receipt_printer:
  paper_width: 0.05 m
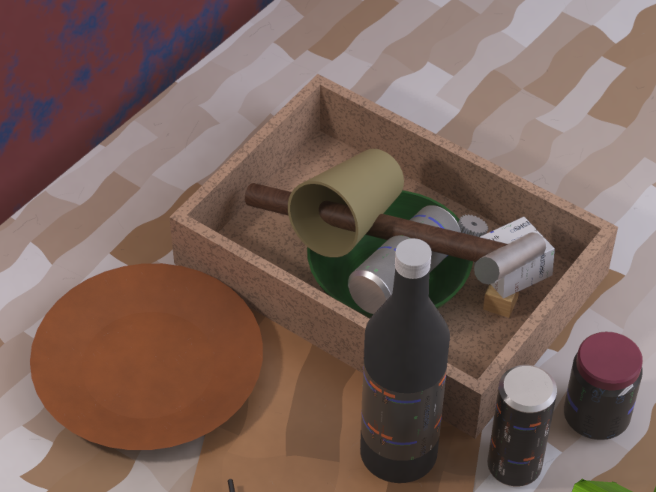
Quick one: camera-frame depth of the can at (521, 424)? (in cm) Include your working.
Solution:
True span ≈ 5.1 cm
Edges: (493, 420), (548, 431)
Apparent span = √((548 - 493)² + (431 - 420)²) = 56 px
Focal length ≈ 1690 px
Depth = focal length · true span / apparent span = 1690 · 5.1 / 56 = 153.9 cm
